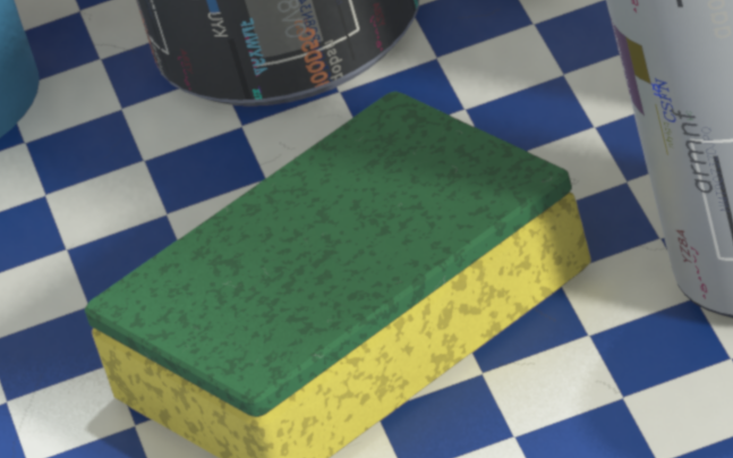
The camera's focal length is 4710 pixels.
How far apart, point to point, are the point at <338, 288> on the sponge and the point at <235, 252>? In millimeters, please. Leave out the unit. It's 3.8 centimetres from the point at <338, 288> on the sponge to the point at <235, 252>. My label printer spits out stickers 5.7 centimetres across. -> 38
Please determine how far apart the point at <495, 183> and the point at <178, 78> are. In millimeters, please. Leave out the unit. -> 154
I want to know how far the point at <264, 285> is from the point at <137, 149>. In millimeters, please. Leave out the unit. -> 137
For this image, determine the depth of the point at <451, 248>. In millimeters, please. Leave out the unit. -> 1241
